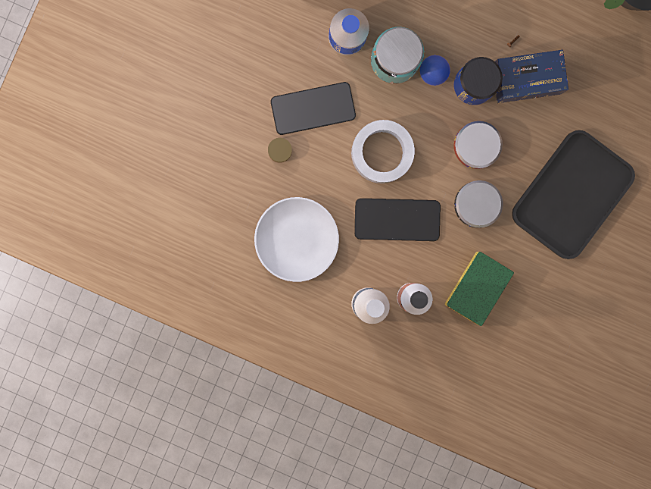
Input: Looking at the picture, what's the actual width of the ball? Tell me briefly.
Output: Something like 0.05 meters.
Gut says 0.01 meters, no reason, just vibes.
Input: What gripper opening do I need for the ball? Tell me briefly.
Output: Somewhere near 0.05 meters.
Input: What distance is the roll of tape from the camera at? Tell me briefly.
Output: Estimated at 2.65 meters.
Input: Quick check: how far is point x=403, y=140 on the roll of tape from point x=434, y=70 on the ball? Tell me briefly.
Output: Around 0.14 meters.
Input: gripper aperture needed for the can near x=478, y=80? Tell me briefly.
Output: I'd say 0.09 meters.
